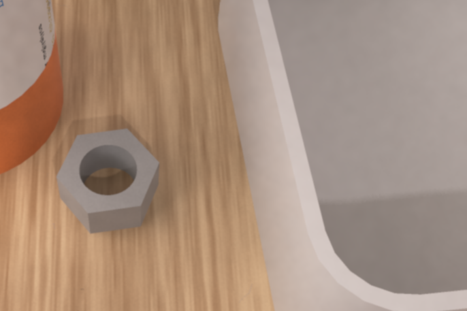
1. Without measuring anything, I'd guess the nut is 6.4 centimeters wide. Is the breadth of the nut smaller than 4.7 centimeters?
yes
